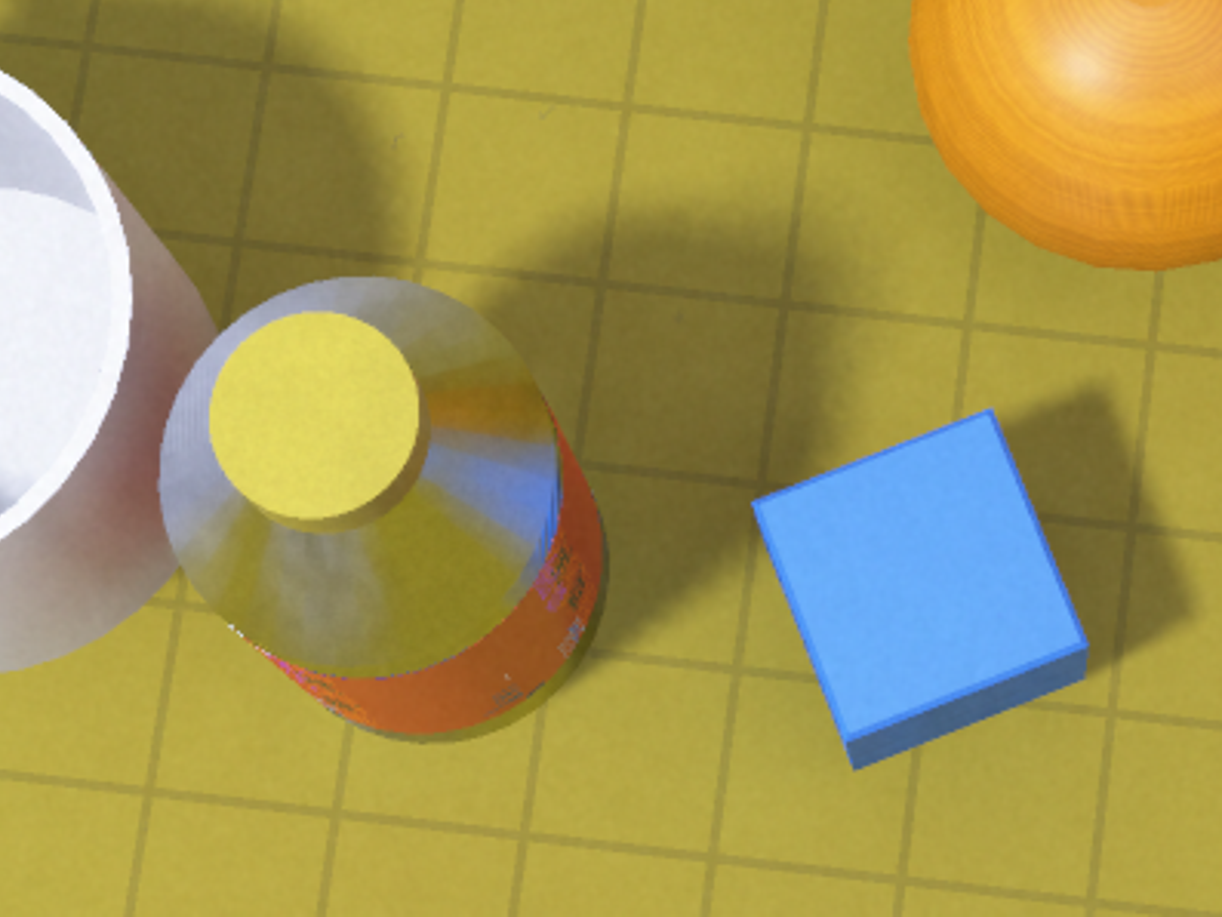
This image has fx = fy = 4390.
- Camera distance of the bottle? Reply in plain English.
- The camera is separated from the bottle by 0.631 metres.
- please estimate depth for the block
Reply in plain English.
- The block has a depth from the camera of 0.714 metres.
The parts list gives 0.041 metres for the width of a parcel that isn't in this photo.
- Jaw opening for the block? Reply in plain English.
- The width across the block works out to 0.043 metres.
